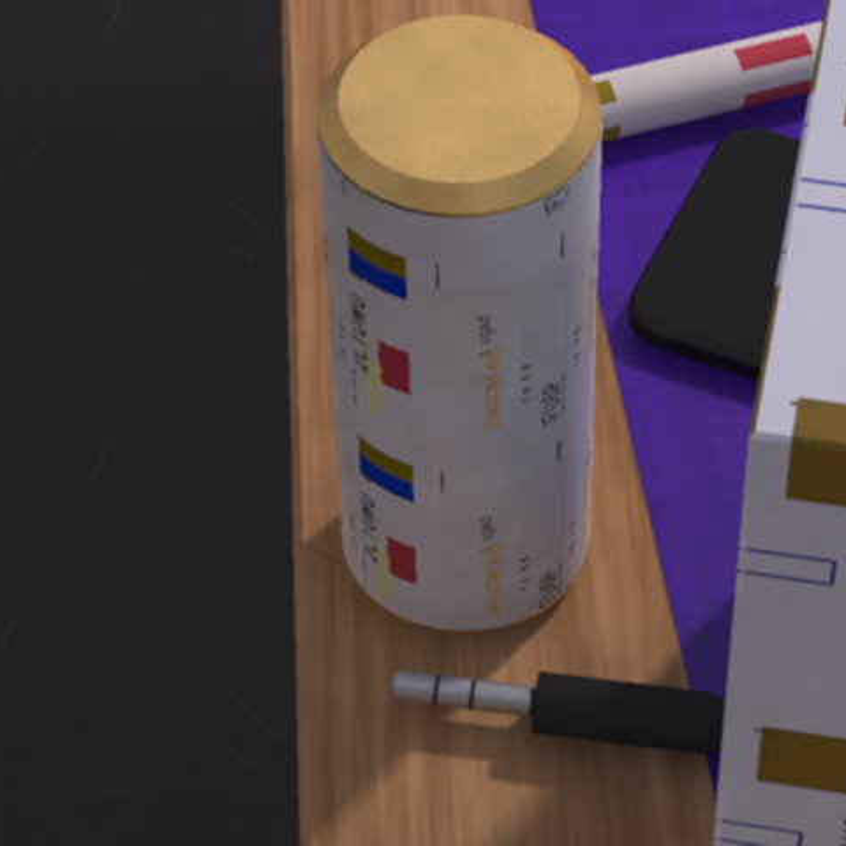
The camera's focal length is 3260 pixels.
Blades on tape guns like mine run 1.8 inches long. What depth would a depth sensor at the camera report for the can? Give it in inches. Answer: ~24.1 inches
